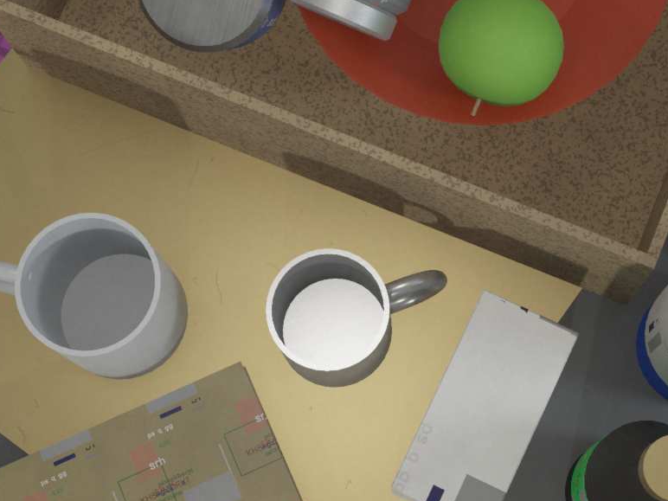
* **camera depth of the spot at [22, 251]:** 99 cm
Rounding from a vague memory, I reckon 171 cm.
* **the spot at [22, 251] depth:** 99 cm
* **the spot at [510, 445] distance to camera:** 88 cm
